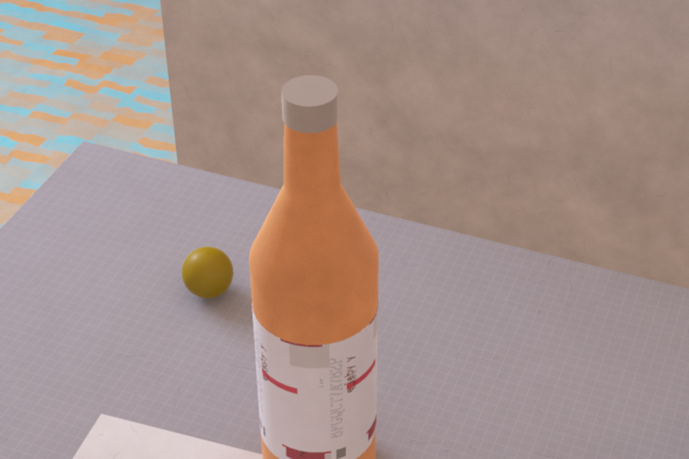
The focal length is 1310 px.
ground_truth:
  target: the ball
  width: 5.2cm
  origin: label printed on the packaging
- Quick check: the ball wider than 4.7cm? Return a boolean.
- True
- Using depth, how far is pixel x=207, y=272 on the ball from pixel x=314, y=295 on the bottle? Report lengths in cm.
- 35.9cm.
